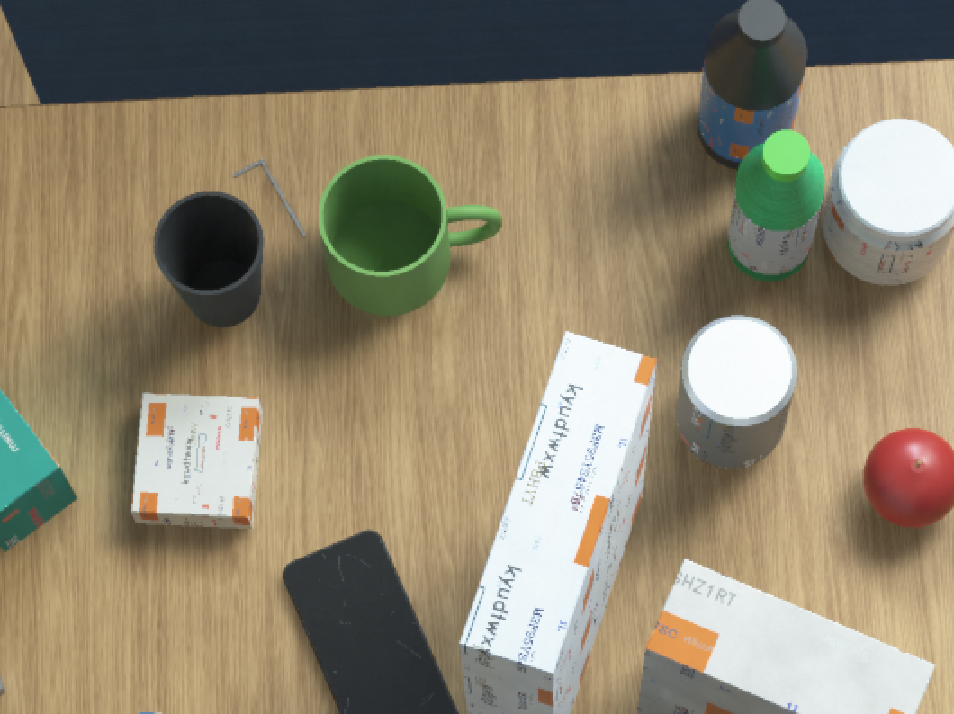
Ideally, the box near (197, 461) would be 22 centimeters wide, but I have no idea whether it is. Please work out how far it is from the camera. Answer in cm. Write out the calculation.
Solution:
Real size ≈ 7.9 cm
Edge pixels: (137, 455), (255, 465)
Size in the image = √((255 − 137)² + (465 − 455)²) = 118 px
Focal length ≈ 3160 px
Depth = focal length × real size ÷ size in the image = 3160 × 7.9 ÷ 118 = 211.6 cm
